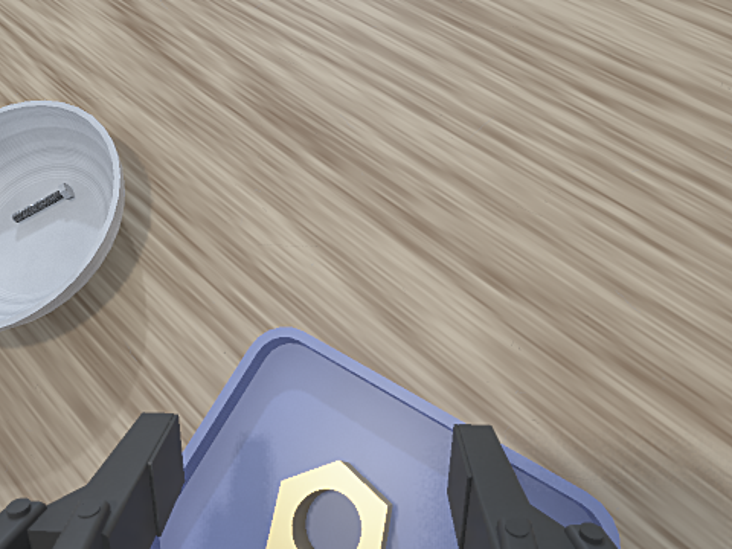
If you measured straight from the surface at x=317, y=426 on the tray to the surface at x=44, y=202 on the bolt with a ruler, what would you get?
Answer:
About 7.2 in.
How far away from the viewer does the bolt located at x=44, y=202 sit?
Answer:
About 10.7 in.
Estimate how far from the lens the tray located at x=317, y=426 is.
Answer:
About 8.7 in.
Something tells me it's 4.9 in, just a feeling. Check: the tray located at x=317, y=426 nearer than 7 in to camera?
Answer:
No.
